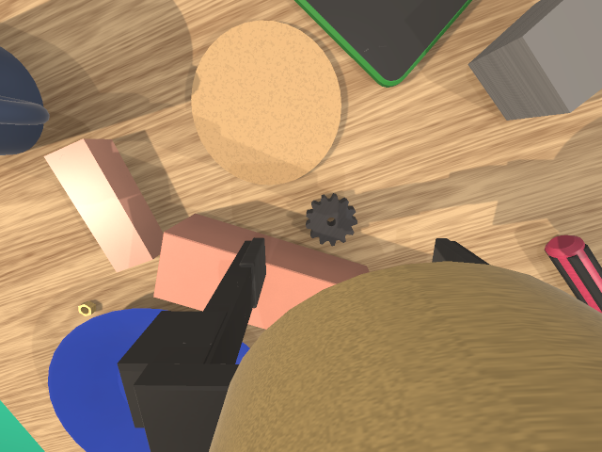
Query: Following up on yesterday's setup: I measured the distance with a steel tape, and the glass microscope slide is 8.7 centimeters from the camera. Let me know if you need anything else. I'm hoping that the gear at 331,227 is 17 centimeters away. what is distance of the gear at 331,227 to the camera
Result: 16.7 centimeters
